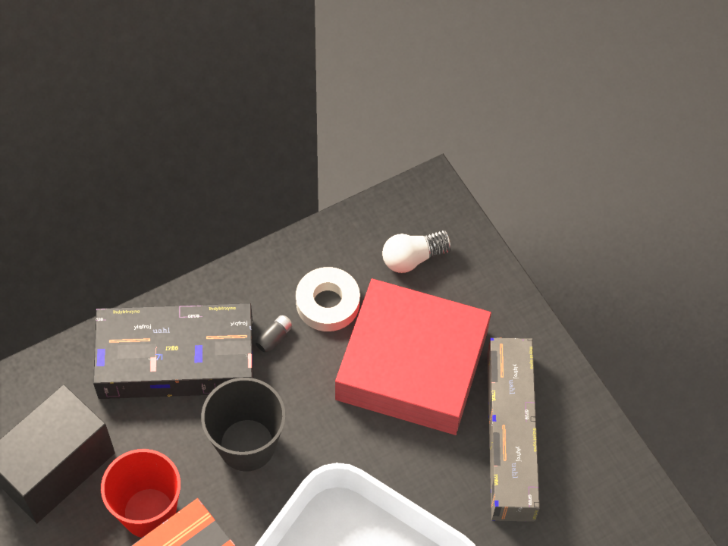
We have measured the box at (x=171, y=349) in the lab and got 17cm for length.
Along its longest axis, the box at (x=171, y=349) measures 17cm.
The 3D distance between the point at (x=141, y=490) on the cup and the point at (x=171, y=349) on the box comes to 15cm.
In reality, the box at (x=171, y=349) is 10cm wide.
